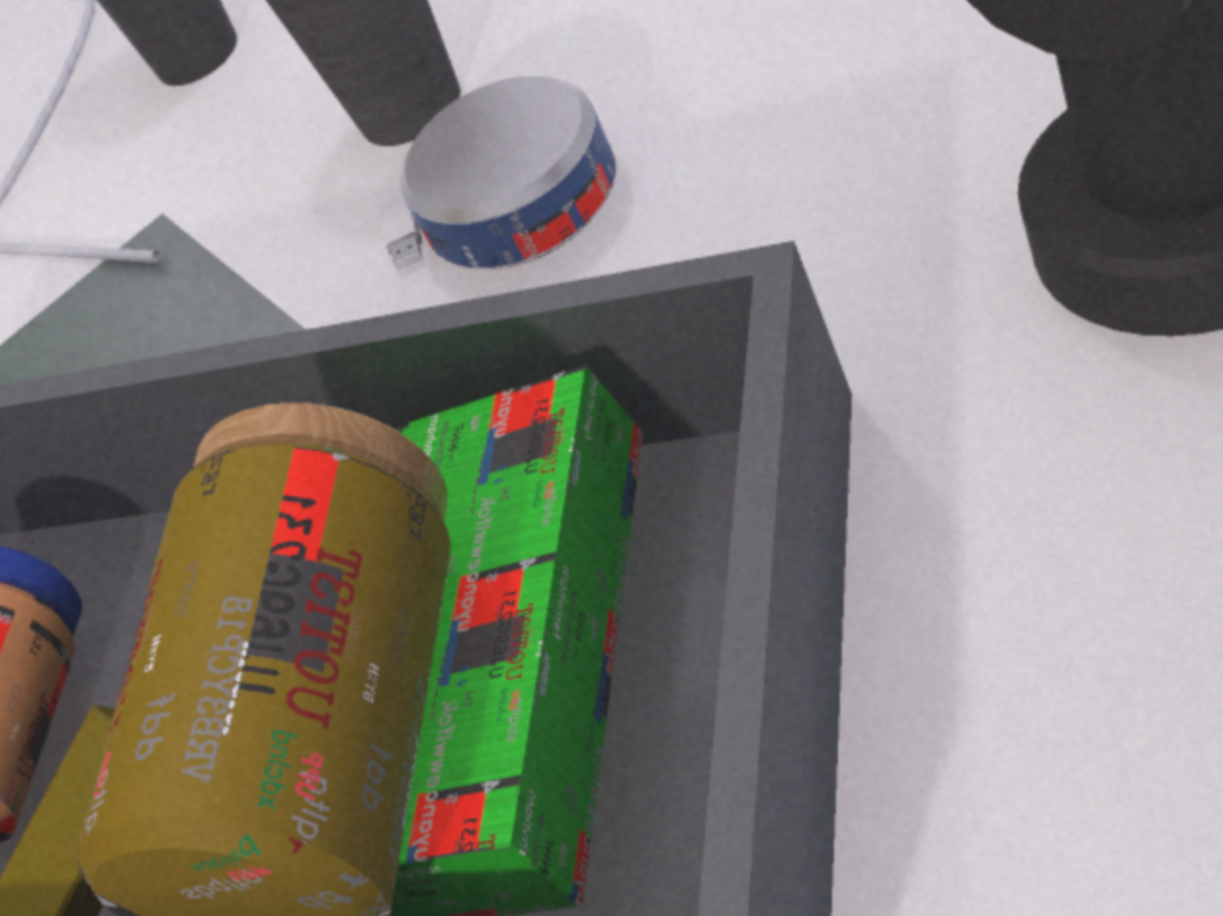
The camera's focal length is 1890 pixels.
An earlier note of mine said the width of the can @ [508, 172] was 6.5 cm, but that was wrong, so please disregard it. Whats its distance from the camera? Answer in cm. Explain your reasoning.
Physical size ≈ 8.2 cm
Opposite edges: (415, 219), (600, 127)
Size in the image = √((600 - 415)² + (219 - 127)²) = 207 px
Distance = focal length · physical size / size in the image = 1890 · 8.2 / 207 = 74.9 cm
